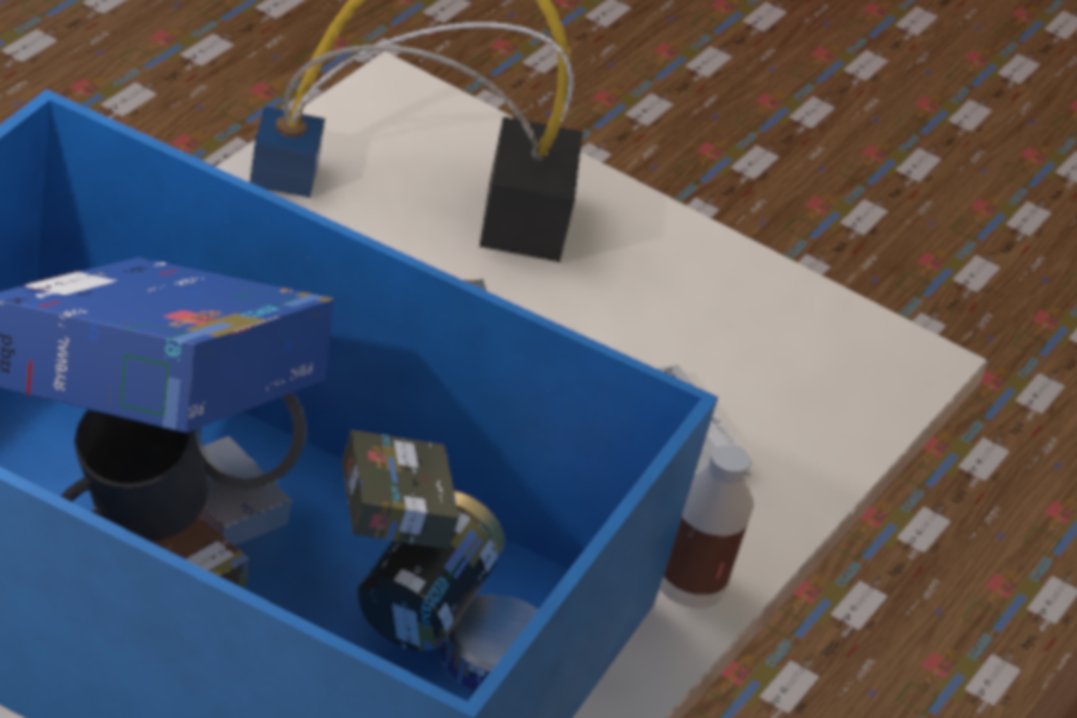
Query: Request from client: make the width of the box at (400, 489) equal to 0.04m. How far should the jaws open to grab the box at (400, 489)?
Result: 0.08m
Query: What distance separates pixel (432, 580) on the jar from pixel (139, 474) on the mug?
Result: 0.24m
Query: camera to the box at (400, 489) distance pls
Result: 1.92m
